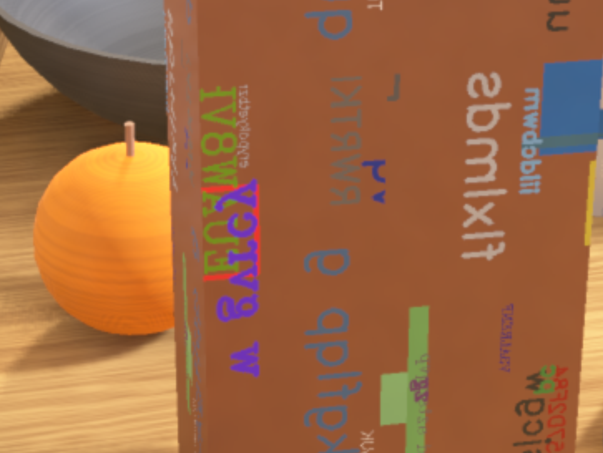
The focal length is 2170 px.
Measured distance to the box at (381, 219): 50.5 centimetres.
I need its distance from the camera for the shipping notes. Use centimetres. 50.5 centimetres.
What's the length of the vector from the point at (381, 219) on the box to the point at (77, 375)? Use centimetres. About 16.2 centimetres.
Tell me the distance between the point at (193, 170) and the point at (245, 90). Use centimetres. About 3 centimetres.
